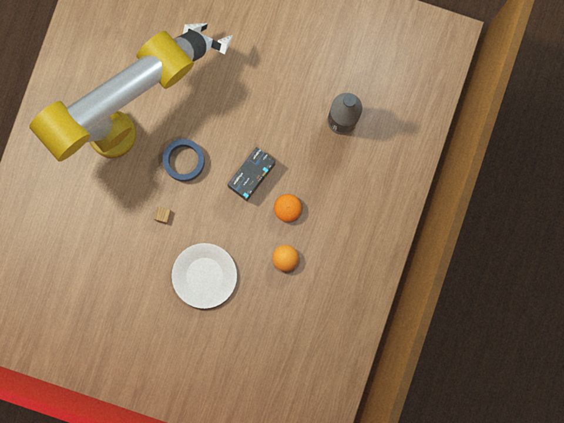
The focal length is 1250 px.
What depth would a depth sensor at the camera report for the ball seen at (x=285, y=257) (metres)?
3.12 m
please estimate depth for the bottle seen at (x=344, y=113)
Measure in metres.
2.99 m
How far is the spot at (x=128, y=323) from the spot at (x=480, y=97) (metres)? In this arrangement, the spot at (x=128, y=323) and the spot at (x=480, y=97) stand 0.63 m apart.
0.63 m
